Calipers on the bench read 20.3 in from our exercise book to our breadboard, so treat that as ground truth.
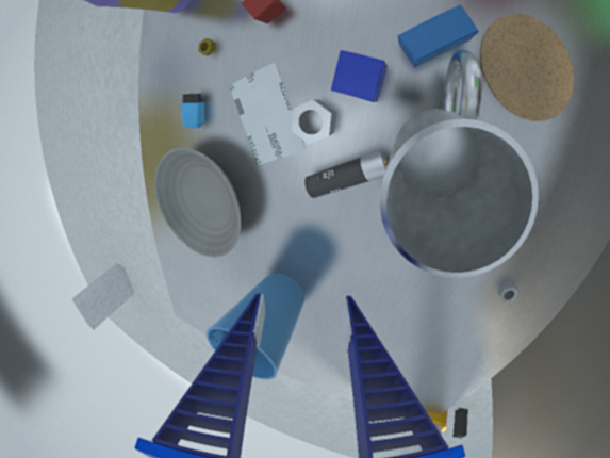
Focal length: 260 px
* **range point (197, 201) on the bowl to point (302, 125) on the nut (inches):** 6.8
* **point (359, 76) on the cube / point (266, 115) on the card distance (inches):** 3.9
